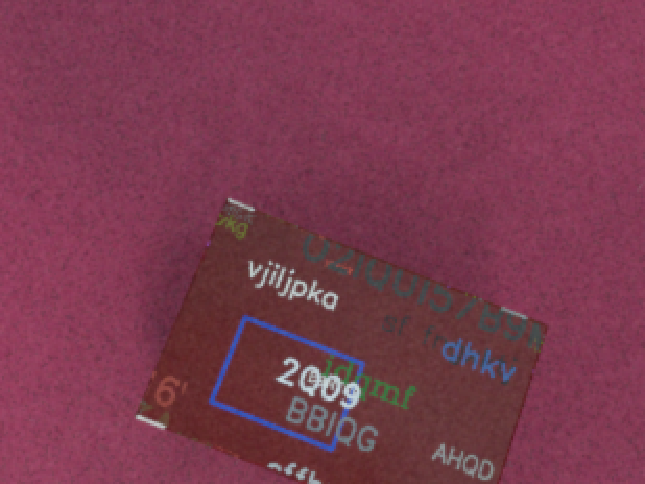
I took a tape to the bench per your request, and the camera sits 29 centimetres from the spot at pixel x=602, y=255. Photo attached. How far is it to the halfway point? Going by the figure you gave, it's 14.5 centimetres.
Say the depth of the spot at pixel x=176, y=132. That's 28.3 centimetres.
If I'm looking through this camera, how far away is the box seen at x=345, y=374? That's 22.2 centimetres.
